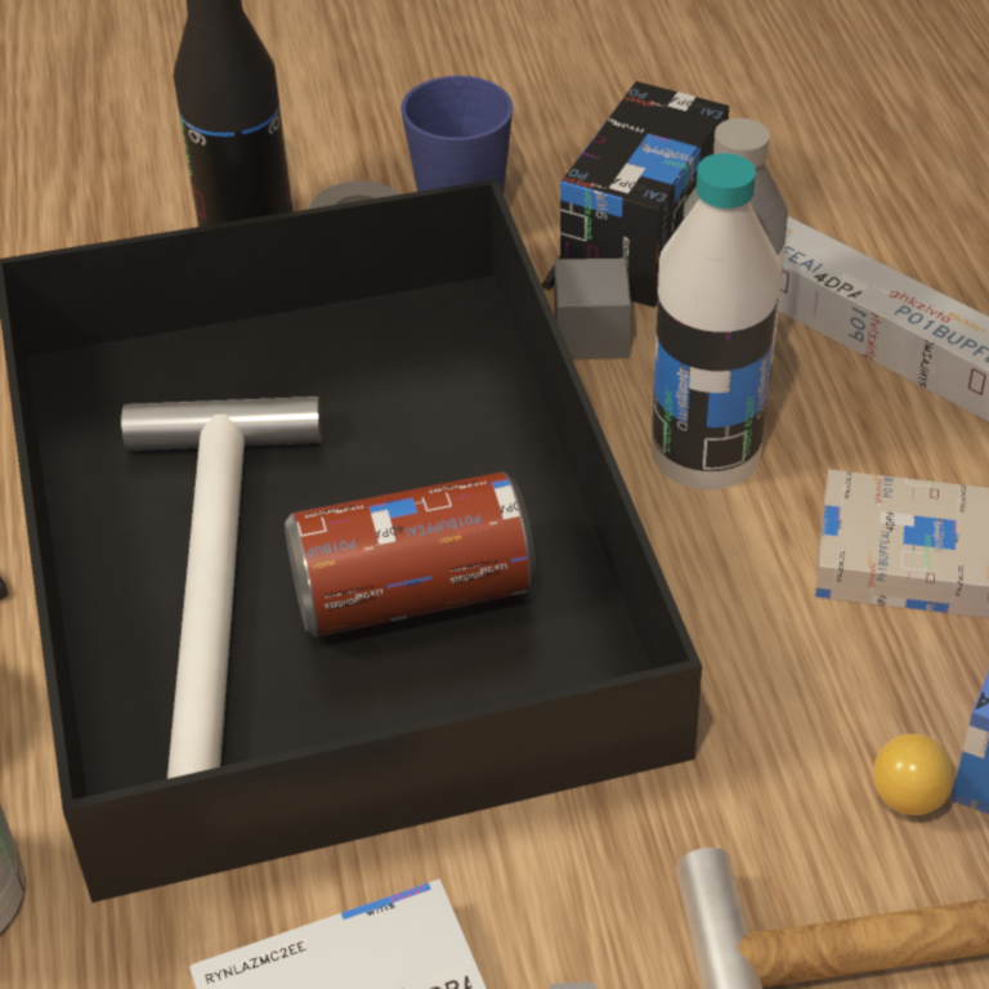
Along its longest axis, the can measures 123 millimetres.
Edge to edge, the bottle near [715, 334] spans 63 millimetres.
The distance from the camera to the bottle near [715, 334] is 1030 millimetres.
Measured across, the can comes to 63 millimetres.
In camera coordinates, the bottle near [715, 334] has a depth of 1030 millimetres.
